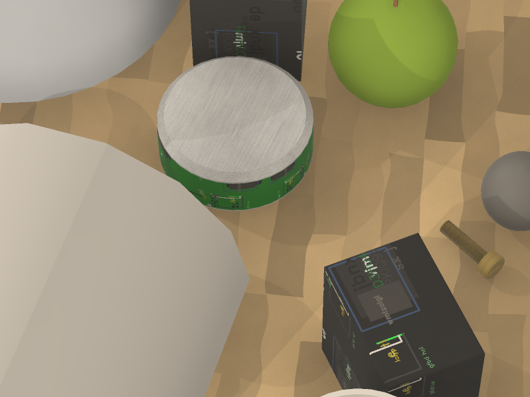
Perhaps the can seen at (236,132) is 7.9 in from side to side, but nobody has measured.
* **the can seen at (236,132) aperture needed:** 3.3 in.
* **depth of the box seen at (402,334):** 41.9 in.
